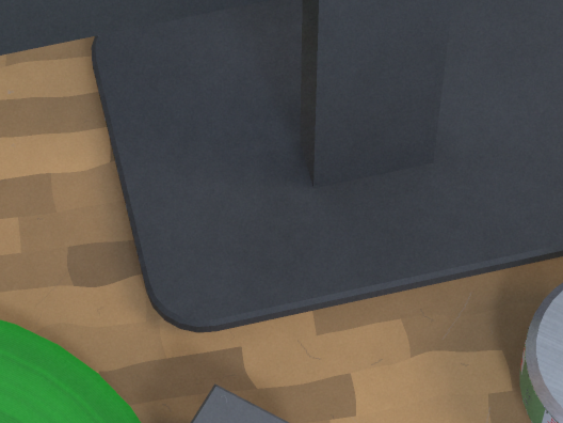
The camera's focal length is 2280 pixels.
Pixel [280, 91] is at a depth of 103.9 centimetres.
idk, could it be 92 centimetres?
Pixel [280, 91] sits 103.9 centimetres from the camera.
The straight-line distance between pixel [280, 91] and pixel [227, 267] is 9.3 centimetres.
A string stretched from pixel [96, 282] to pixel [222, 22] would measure 14.1 centimetres.
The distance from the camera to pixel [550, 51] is 105 centimetres.
